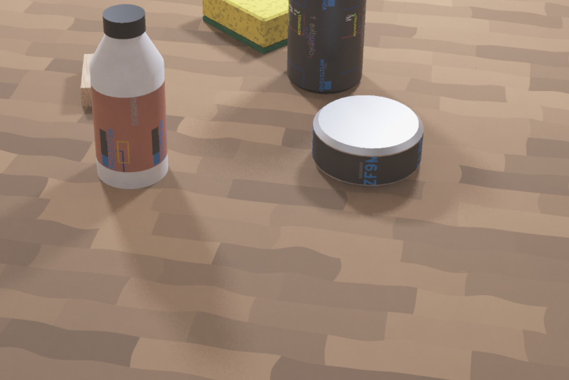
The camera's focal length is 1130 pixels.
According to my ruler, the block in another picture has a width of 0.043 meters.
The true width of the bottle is 0.053 meters.
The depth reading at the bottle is 0.807 meters.
